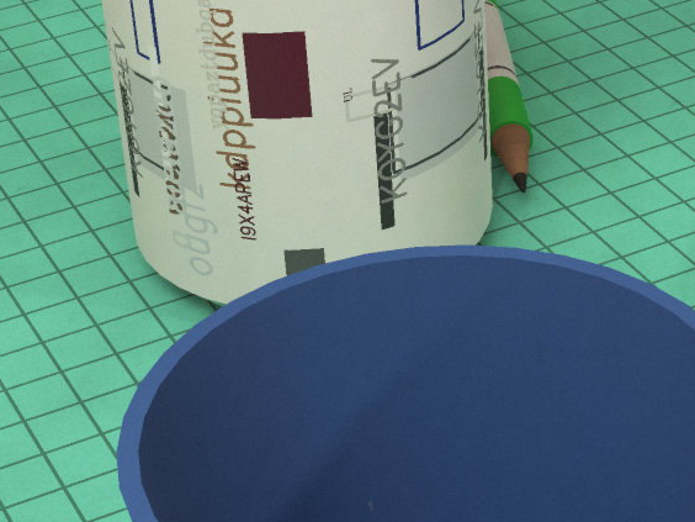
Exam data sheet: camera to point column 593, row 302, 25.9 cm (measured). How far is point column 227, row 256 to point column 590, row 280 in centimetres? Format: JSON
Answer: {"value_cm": 11.1}
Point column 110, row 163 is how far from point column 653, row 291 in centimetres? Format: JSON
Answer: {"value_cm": 18.1}
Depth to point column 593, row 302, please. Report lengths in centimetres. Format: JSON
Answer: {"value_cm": 25.9}
